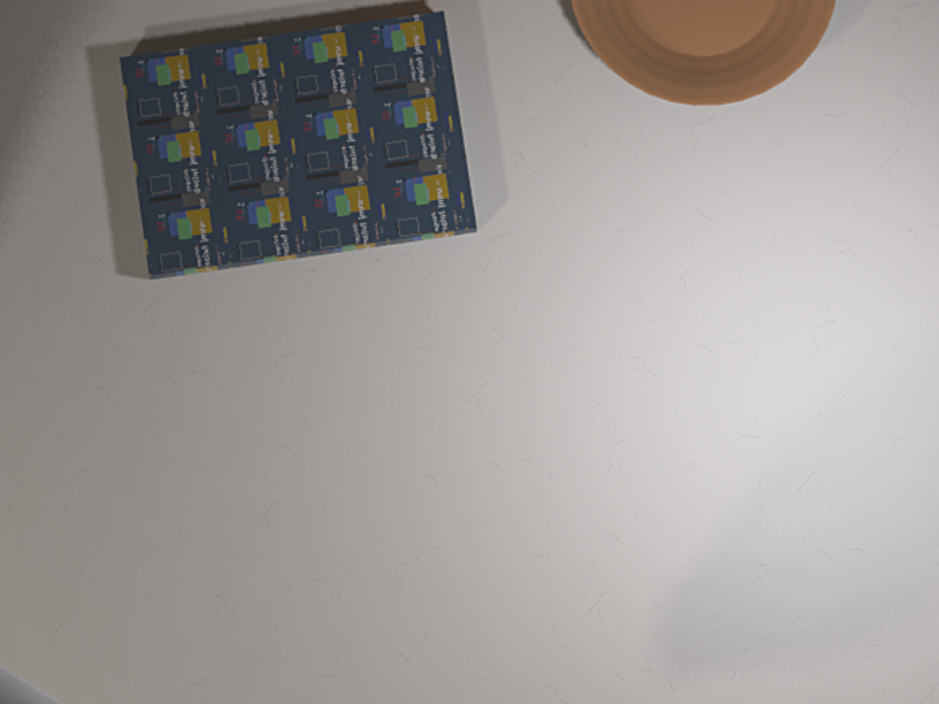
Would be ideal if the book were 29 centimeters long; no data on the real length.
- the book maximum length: 24 centimeters
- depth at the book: 267 centimeters
